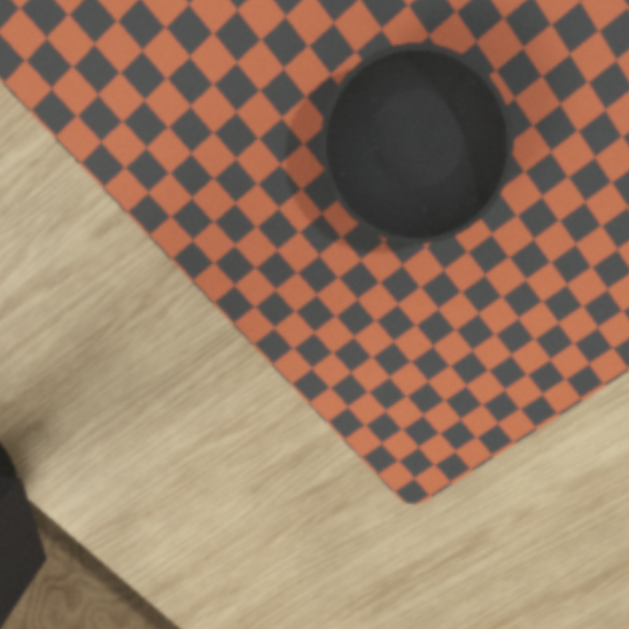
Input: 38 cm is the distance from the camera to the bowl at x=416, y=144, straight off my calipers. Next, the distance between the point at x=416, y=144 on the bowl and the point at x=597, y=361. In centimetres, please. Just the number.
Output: 15.6
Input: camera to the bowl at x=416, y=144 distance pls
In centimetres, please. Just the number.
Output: 38
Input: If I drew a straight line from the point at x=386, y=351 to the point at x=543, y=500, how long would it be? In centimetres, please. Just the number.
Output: 13.9
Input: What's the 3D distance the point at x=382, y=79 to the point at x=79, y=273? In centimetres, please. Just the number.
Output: 19.2
